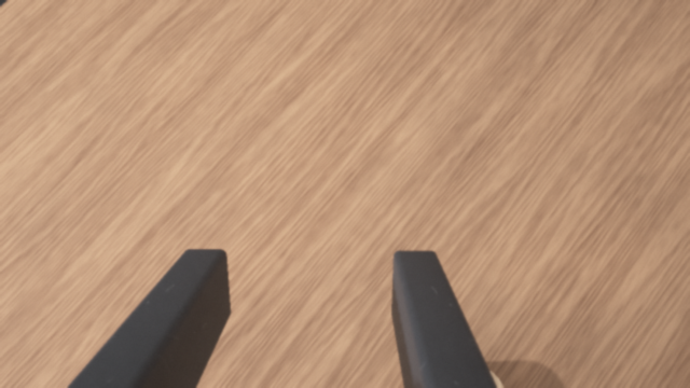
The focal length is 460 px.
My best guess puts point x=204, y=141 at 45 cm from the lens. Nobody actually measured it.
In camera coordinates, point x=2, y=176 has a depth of 38.9 cm.
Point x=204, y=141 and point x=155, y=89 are 7.2 cm apart.
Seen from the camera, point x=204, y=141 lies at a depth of 36.9 cm.
